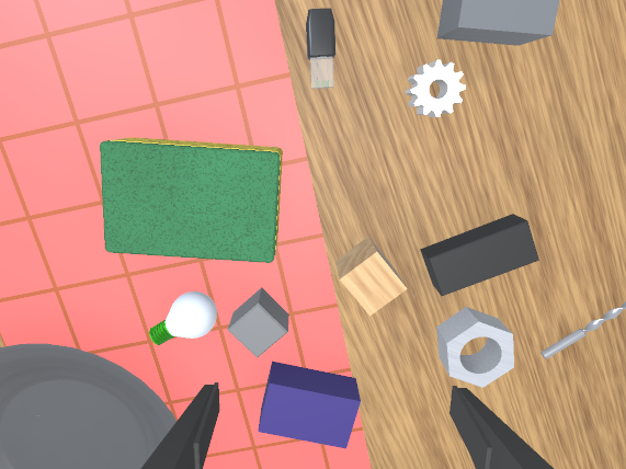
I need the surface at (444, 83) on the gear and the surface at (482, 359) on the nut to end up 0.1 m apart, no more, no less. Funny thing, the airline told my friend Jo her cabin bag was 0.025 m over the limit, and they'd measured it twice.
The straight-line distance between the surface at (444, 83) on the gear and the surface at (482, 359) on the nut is 0.17 m.
